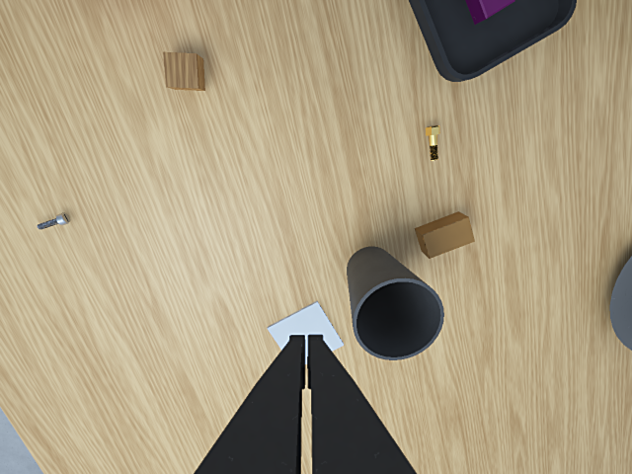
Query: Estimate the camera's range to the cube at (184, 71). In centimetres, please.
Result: around 30.4 cm
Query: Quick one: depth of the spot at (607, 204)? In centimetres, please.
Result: around 39.7 cm
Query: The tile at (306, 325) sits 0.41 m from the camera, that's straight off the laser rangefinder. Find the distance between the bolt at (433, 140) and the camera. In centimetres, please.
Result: around 35.1 cm
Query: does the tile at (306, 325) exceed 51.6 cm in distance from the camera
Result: no
